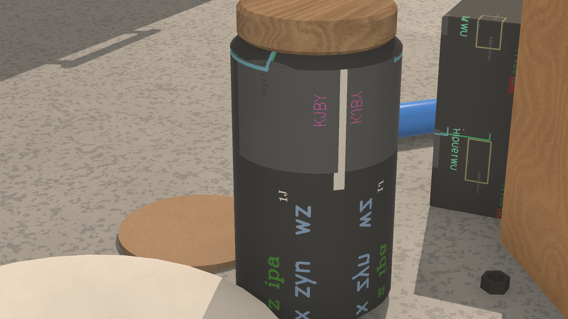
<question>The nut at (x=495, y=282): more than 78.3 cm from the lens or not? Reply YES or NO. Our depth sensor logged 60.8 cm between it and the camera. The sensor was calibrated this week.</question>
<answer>NO.</answer>
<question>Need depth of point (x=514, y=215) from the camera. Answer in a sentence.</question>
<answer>Point (x=514, y=215) is at a depth of 65 cm.</answer>
